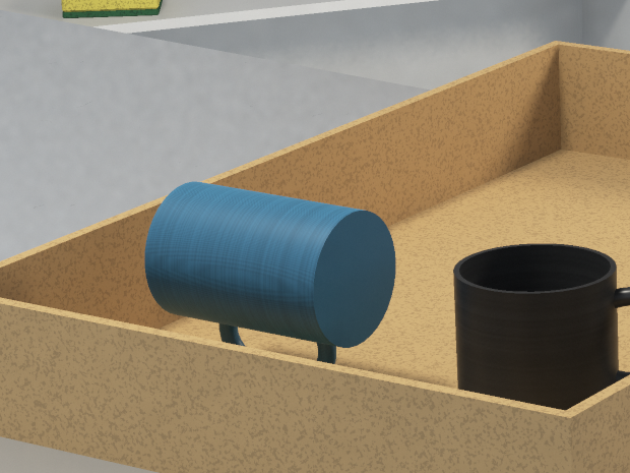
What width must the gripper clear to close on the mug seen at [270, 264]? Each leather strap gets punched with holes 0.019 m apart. 0.07 m
